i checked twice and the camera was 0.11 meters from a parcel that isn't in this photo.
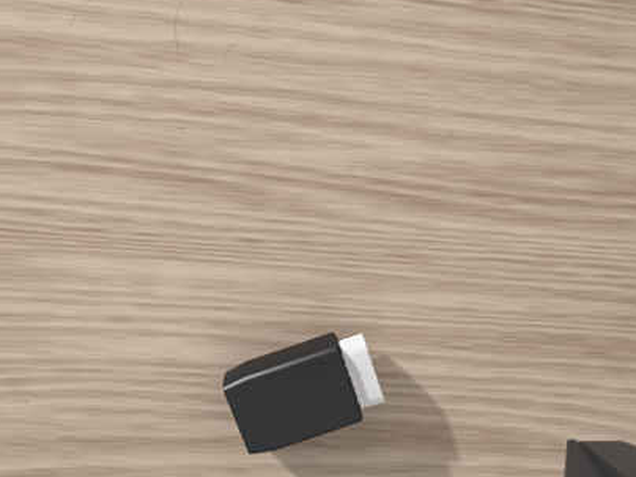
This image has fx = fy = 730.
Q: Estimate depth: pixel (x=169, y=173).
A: The depth of pixel (x=169, y=173) is 0.173 meters.
